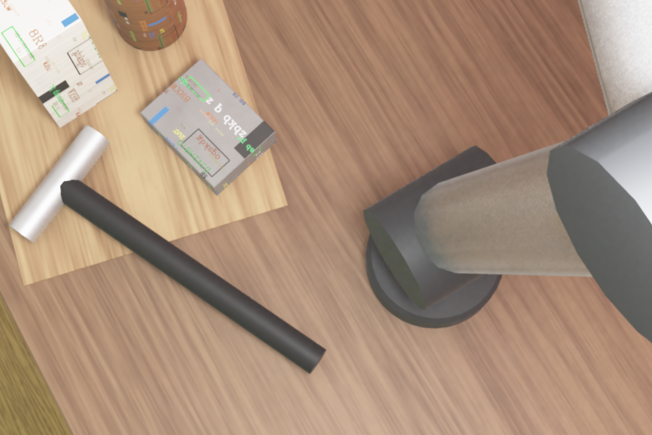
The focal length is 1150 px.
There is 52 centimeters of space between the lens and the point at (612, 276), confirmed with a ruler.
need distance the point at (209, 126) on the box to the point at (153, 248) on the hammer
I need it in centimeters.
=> Straight line: 14 cm.
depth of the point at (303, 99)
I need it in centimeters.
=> Depth: 124.6 cm.
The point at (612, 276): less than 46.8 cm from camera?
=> Nope.
